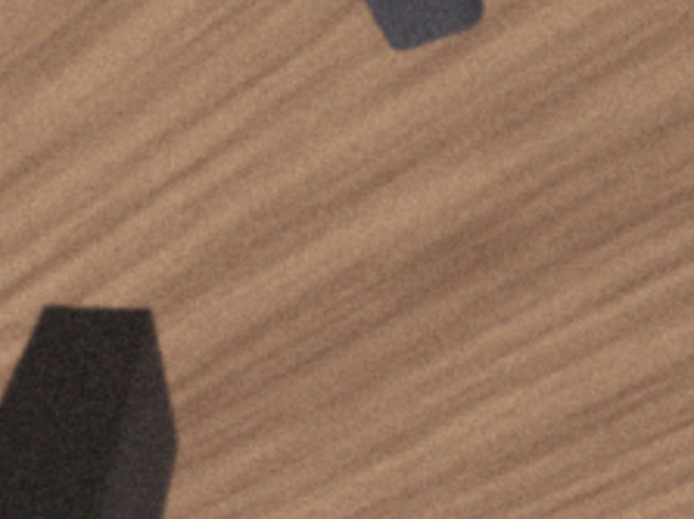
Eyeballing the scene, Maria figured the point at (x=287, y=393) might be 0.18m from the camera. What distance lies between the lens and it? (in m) 0.291m
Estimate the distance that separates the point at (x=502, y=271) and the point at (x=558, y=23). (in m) 0.058m
